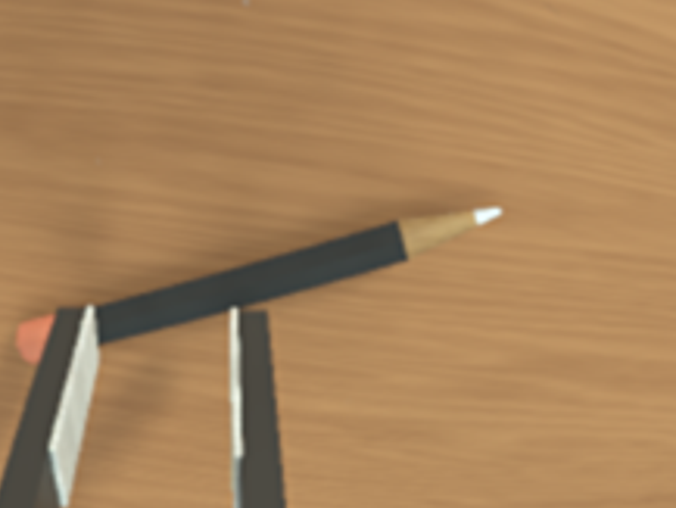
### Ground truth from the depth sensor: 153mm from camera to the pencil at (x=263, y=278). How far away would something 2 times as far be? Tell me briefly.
It works out to 306mm.

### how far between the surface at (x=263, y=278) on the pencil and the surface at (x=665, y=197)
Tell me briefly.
It comes to 100mm.

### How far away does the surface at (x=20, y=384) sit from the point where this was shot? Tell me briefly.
The depth is 173mm.

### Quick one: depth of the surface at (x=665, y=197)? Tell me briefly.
166mm.

